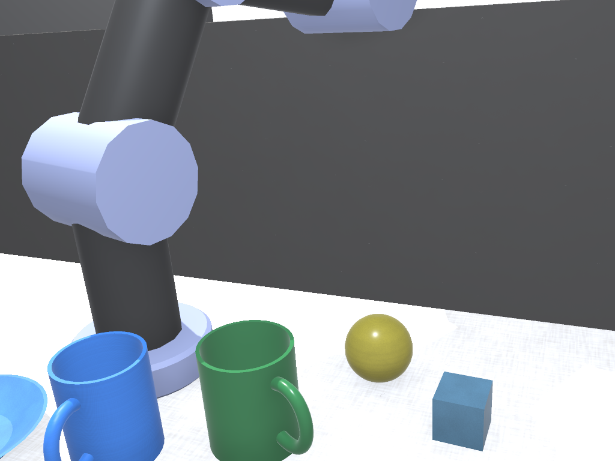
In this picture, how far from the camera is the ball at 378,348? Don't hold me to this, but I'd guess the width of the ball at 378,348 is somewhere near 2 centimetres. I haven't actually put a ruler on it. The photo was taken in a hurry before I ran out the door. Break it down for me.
Physical span ≈ 5.7 cm
Edges: (354, 323), (402, 372)
Span in pixels = √((402 - 354)² + (372 - 323)²) = 69 px
Focal length ≈ 610 px
Distance from the camera = focal length · physical span / span in pixels = 610 · 5.7 / 69 = 50.4 cm
